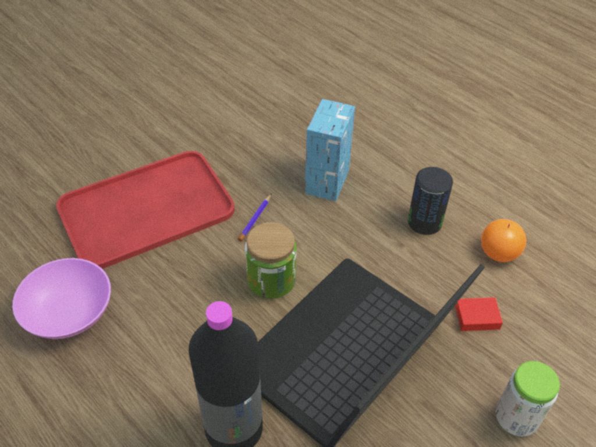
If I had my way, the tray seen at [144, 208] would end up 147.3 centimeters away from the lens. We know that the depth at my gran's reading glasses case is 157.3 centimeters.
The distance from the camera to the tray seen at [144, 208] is 134 centimeters.
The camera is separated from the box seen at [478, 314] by 116.7 centimeters.
